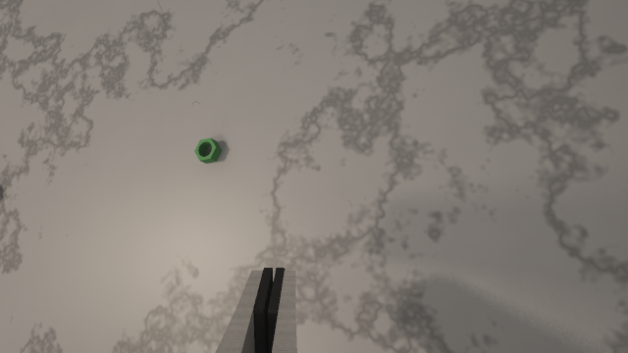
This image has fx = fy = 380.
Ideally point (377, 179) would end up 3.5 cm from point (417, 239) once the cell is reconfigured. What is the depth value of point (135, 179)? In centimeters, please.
18.3 cm
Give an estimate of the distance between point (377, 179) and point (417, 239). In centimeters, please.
2.6 cm
